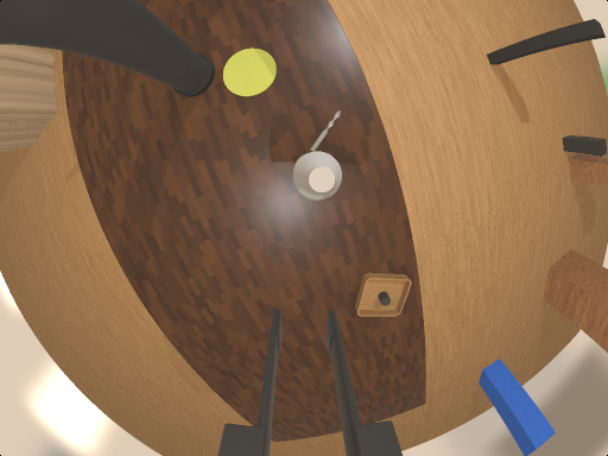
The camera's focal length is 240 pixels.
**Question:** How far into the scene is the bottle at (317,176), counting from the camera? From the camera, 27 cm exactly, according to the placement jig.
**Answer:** 27 cm

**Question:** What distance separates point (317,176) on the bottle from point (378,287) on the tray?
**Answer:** 35.9 cm

